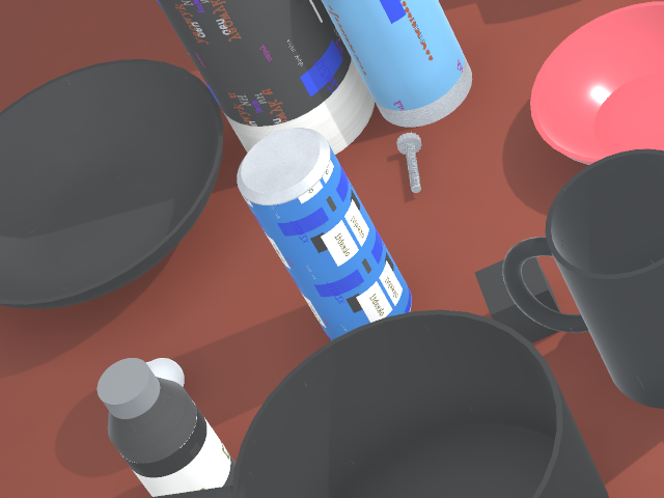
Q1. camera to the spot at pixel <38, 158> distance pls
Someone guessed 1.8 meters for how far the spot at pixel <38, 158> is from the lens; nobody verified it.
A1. 1.54 meters.

